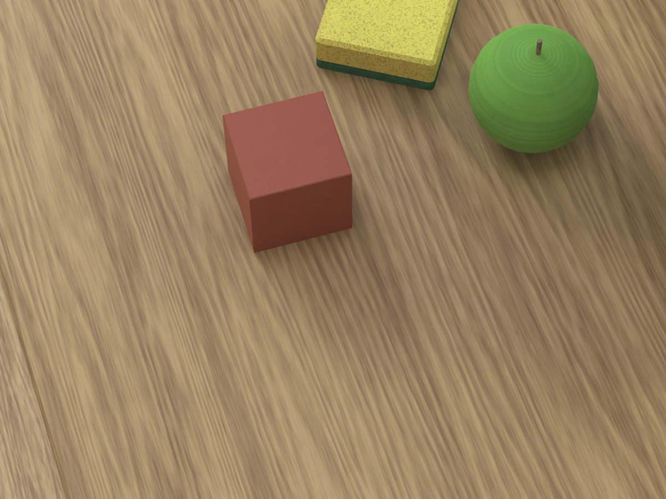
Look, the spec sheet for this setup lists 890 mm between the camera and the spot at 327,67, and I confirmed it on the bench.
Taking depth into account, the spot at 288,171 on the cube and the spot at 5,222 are 134 mm apart.
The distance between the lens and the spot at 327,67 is 890 mm.
